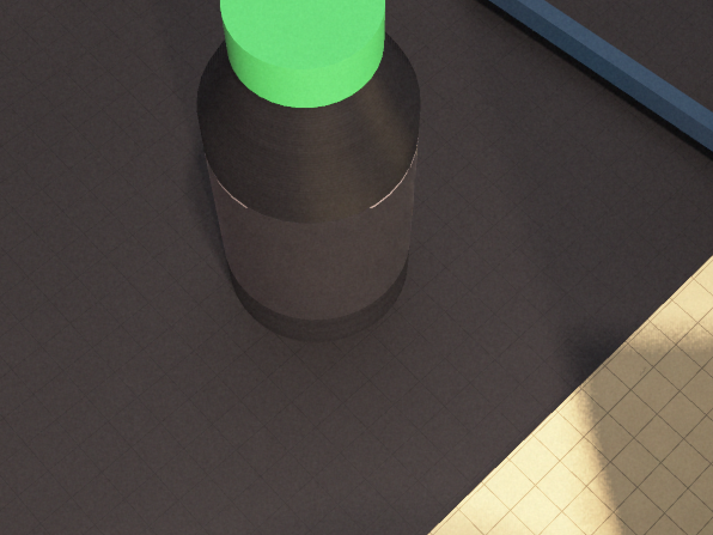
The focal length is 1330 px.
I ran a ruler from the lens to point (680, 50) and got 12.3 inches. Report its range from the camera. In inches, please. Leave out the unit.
12.3
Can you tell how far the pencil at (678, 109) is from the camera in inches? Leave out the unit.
11.7
